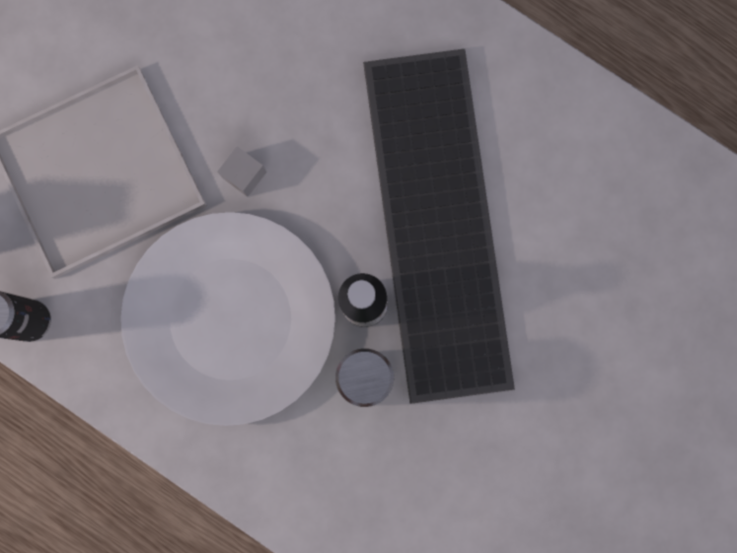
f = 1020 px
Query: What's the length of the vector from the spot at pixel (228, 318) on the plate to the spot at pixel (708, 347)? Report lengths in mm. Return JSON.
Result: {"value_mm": 598}
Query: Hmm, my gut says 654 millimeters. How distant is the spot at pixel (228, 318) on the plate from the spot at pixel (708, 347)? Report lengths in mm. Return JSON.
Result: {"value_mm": 598}
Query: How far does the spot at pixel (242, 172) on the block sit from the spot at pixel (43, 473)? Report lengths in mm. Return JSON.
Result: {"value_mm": 987}
